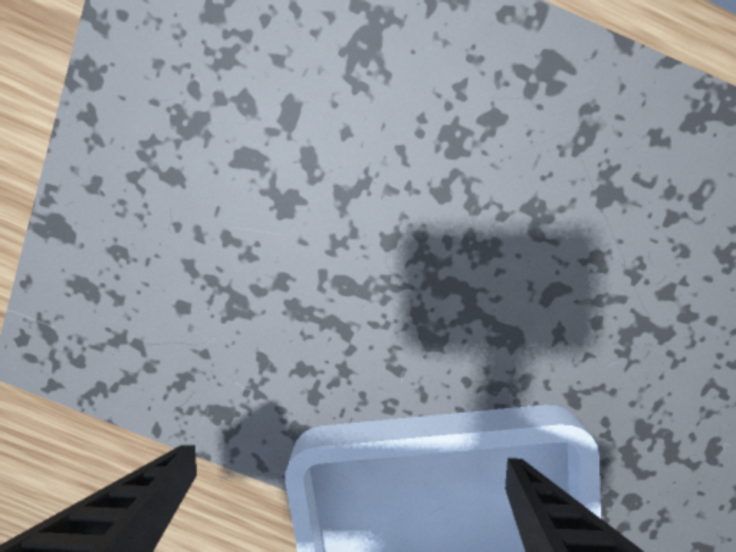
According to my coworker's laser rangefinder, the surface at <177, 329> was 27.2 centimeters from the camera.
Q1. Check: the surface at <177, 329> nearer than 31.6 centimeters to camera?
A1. yes

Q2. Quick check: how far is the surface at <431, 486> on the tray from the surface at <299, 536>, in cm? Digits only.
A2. 8.2

